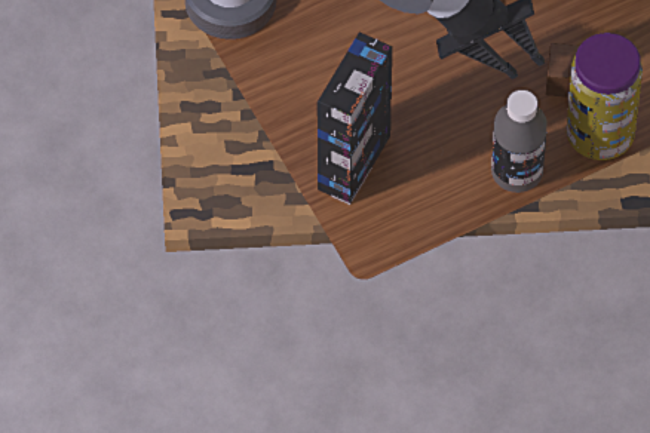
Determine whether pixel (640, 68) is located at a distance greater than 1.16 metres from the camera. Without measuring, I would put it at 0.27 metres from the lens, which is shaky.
Yep.

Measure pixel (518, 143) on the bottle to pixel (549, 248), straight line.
About 1.01 metres.

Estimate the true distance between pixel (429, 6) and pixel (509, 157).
About 0.24 metres.

